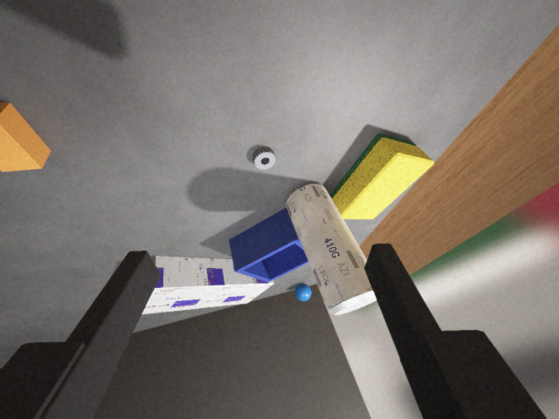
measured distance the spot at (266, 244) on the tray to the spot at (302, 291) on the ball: 0.334 m.
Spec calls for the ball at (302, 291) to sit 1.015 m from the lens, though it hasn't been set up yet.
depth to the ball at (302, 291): 0.544 m.
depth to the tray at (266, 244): 0.264 m.
